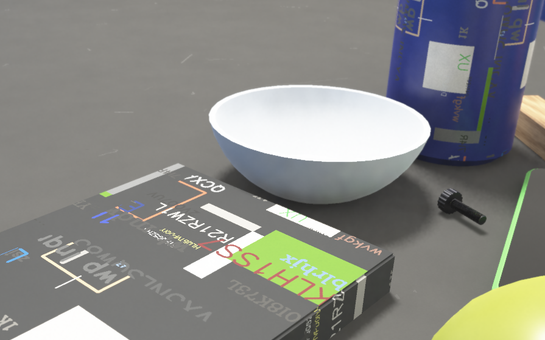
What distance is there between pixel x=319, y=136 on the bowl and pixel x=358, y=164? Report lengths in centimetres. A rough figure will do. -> Roughly 9 cm.
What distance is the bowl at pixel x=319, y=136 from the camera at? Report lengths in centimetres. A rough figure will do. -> Maybe 40 cm.
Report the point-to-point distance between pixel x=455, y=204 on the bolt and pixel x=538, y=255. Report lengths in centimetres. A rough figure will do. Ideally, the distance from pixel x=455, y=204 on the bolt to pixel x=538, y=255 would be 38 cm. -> Around 5 cm, point to point.
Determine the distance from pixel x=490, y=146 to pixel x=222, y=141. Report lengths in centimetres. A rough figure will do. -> Roughly 16 cm.
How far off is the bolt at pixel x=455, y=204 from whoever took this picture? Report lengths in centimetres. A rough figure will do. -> That's 34 cm.
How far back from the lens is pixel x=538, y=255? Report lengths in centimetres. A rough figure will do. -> Estimated at 30 cm.
